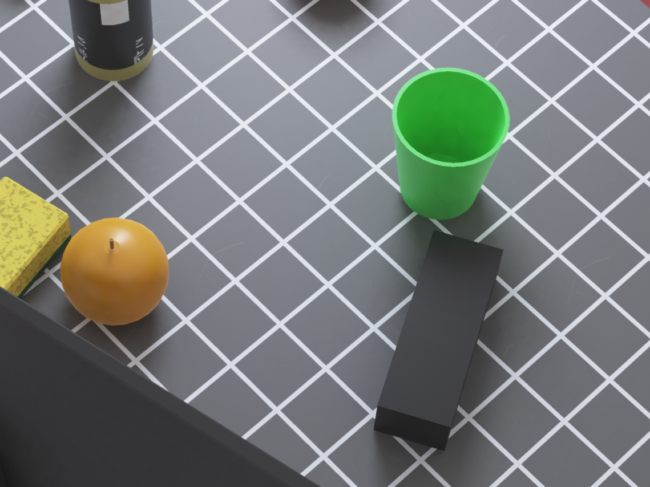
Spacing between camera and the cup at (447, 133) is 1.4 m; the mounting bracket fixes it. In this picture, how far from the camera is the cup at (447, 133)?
1.4 m
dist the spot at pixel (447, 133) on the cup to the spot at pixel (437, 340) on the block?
0.17 m
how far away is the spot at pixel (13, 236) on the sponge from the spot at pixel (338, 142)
0.25 m
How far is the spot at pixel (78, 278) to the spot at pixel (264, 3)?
0.3 m
